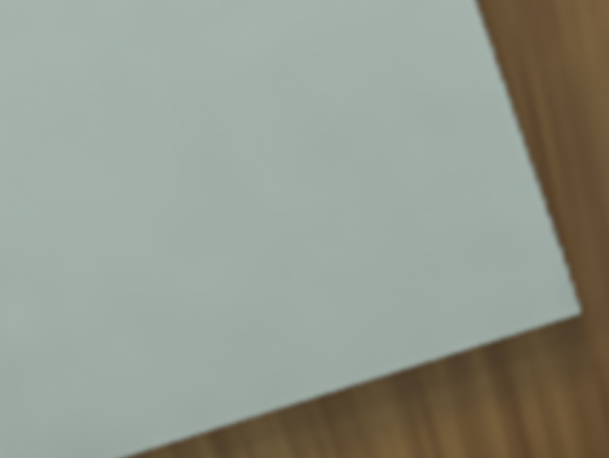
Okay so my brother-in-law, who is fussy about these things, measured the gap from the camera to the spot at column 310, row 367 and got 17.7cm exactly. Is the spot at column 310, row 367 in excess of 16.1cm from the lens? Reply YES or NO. YES
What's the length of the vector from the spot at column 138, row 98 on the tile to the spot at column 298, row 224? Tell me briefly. It comes to 2.8cm.
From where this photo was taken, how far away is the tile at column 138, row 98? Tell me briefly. The depth is 16.6cm.
